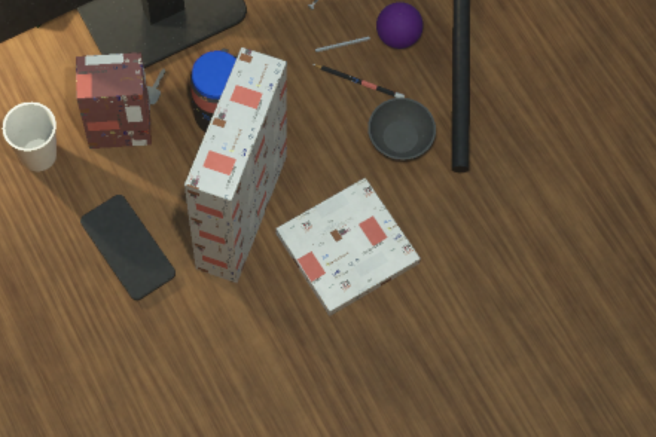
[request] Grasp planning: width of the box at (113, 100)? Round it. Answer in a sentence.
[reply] The box at (113, 100) has a width of 9 cm.
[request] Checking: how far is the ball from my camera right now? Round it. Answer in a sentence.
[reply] Relative to the camera, the ball sits at a depth of 239 cm.
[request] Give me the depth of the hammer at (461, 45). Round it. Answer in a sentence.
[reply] The depth of the hammer at (461, 45) is 242 cm.
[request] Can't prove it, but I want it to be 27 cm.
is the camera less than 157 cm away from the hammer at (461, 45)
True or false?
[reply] false
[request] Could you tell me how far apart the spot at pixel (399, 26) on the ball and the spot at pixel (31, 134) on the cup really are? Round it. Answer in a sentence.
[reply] The spot at pixel (399, 26) on the ball and the spot at pixel (31, 134) on the cup are 54 cm apart.
